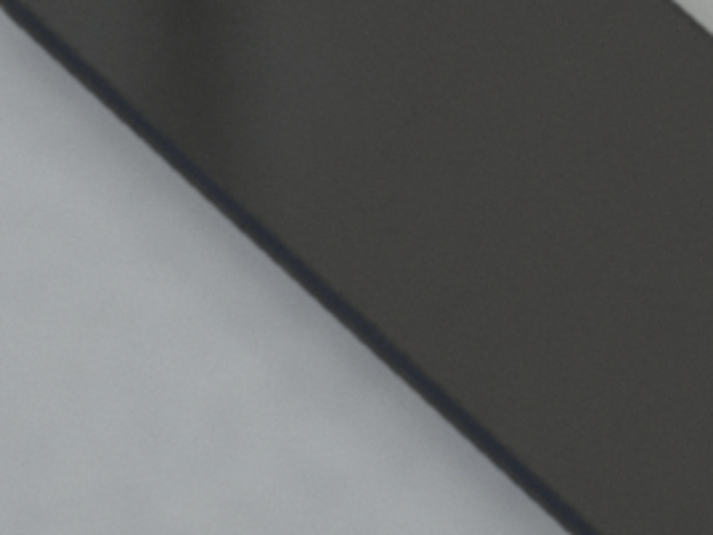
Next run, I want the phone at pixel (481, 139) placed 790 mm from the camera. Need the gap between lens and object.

646 mm

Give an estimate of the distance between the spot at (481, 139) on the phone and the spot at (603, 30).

27 mm

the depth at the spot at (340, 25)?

651 mm

